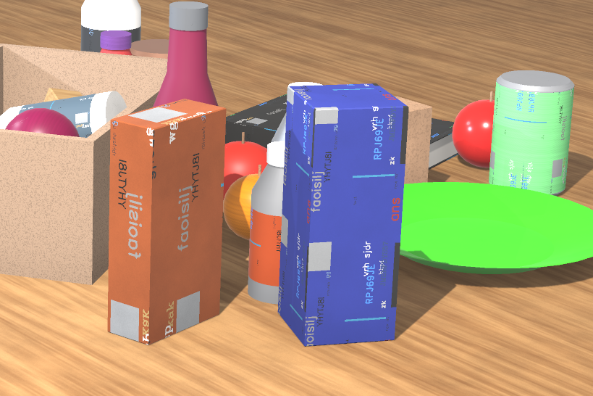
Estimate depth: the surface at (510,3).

approx. 268 centimetres

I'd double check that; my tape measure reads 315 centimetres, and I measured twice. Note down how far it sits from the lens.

315 centimetres

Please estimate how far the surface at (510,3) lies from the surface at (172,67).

approx. 159 centimetres

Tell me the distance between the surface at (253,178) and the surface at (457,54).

approx. 97 centimetres

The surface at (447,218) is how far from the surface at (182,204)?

approx. 45 centimetres

